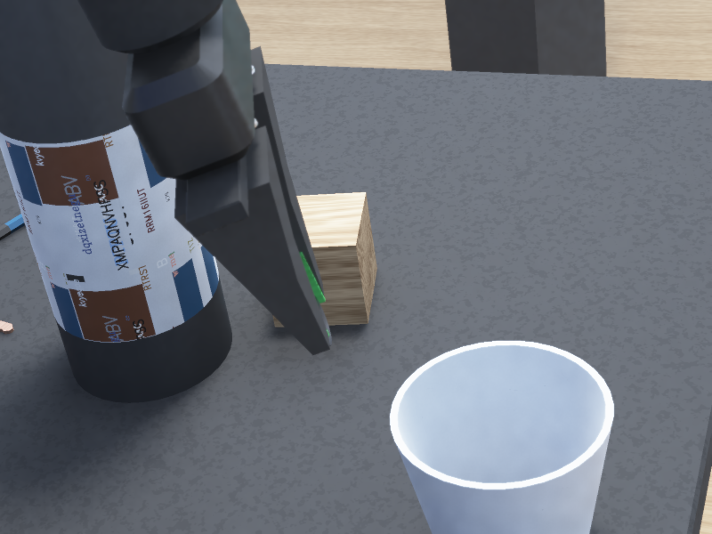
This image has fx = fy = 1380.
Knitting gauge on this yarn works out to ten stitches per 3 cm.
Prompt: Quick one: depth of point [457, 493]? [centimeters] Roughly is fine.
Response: ~53 cm

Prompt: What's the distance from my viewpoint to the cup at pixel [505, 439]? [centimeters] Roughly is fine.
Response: ~61 cm

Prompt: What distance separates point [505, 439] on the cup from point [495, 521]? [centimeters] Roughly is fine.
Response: ~8 cm

